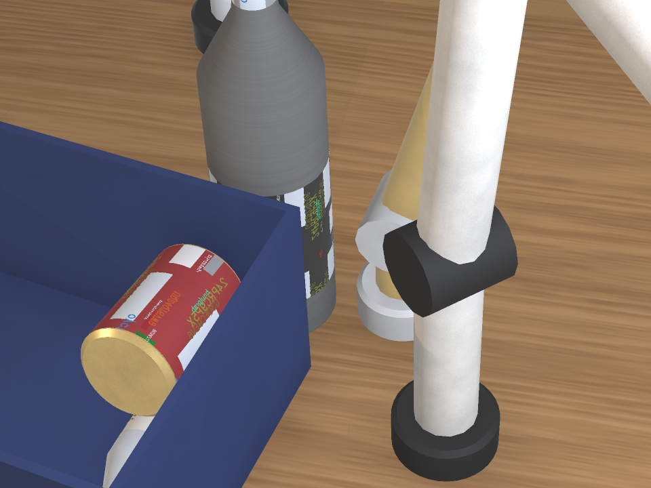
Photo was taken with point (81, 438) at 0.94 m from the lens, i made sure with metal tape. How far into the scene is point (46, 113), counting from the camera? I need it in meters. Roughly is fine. It's 1.15 m away.
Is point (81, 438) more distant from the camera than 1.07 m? No.
